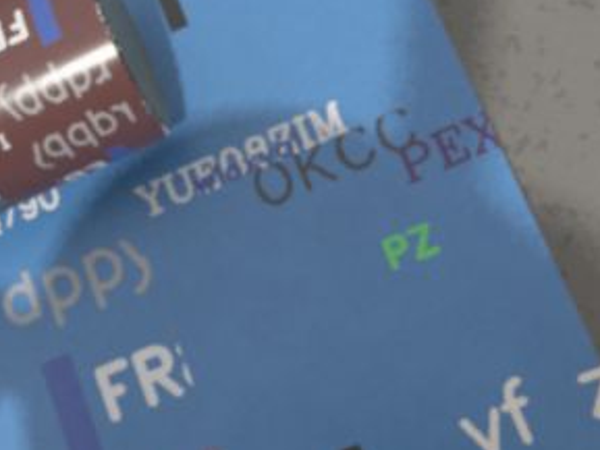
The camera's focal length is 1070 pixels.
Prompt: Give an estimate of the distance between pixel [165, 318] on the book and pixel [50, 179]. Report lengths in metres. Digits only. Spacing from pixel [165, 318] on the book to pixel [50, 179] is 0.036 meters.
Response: 0.036

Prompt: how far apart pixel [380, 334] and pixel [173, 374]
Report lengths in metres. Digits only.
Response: 0.04

